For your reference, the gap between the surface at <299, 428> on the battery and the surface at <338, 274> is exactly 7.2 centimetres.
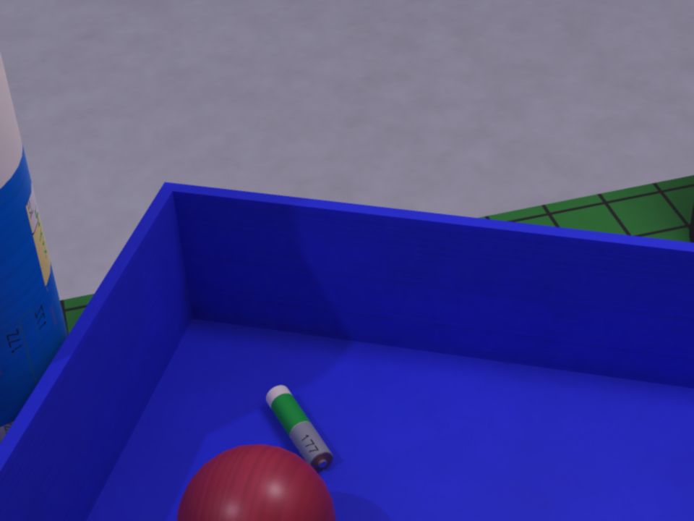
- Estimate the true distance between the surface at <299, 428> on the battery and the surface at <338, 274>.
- I get 7.2 centimetres.
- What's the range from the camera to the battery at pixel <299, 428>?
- 52.5 centimetres from the camera.
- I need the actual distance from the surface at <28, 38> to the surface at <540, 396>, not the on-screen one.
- Straight line: 184.5 centimetres.
